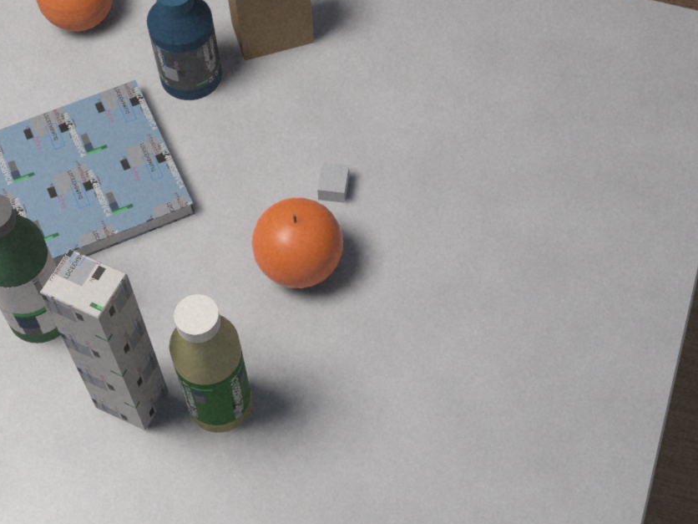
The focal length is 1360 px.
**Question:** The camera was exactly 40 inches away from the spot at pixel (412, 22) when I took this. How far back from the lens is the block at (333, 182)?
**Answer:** About 36.8 inches.

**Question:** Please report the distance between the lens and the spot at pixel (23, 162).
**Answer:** About 37.3 inches.

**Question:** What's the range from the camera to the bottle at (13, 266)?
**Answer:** About 31.9 inches.

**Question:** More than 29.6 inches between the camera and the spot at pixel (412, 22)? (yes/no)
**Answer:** Yes.

